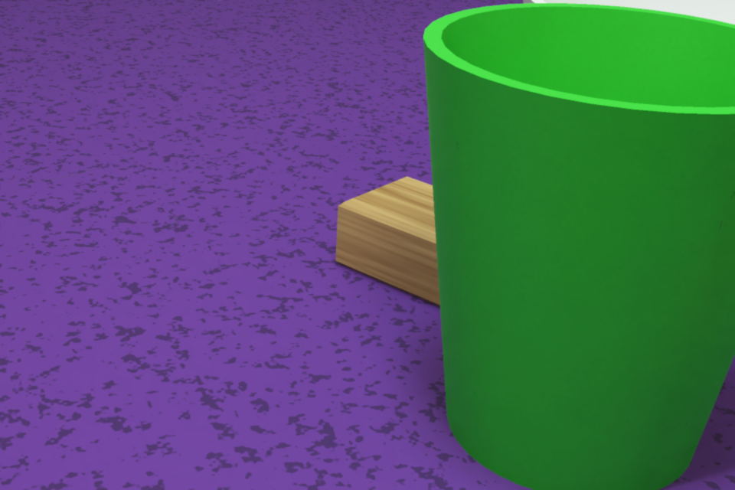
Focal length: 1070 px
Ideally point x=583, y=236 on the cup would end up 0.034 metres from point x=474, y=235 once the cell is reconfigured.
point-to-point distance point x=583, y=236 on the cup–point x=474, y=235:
0.02 metres
